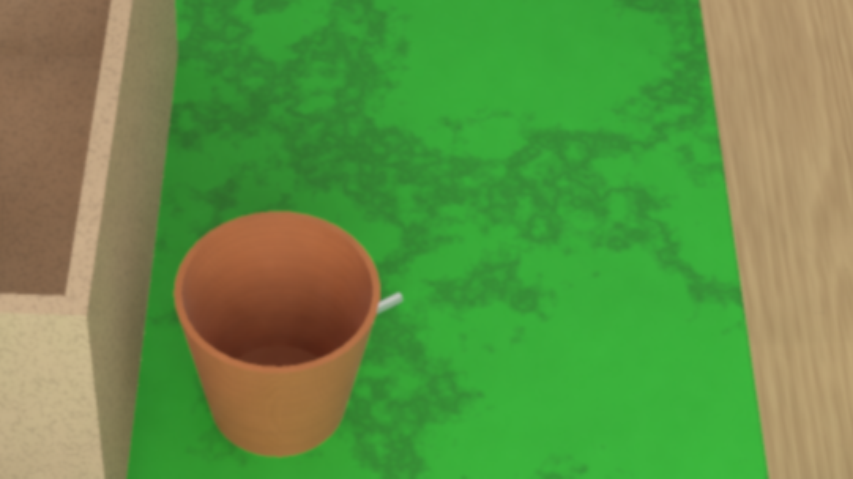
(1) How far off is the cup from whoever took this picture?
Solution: Approx. 0.937 m.
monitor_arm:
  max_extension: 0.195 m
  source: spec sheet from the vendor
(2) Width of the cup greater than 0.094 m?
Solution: Nope.
